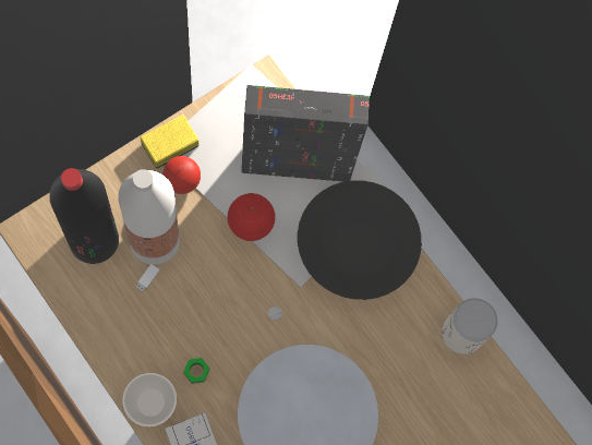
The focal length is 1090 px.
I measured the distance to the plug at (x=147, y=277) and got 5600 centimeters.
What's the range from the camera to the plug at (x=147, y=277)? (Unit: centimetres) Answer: About 190 centimeters, going by the photo. Is 5600 centimeters a typo?
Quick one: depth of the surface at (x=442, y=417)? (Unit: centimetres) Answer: 187 centimeters.
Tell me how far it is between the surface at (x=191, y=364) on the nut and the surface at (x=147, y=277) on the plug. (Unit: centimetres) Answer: 18 centimeters.
